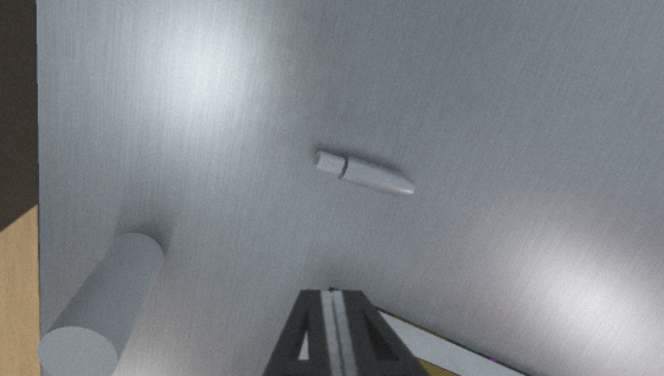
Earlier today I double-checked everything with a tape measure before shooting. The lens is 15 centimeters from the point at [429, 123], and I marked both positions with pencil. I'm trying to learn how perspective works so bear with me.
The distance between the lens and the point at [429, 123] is 15 centimeters.
